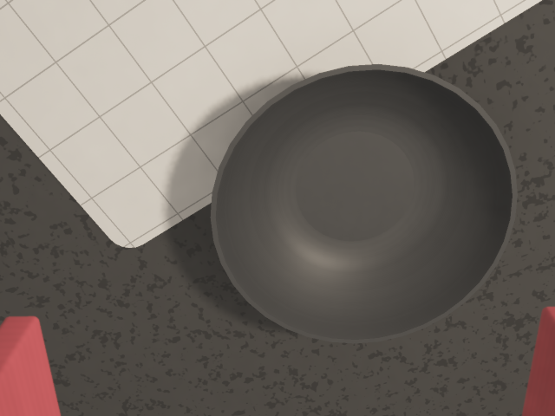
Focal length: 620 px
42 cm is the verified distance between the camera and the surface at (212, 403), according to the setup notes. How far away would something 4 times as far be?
168 cm
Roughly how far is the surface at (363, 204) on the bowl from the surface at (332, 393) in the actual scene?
about 14.4 cm
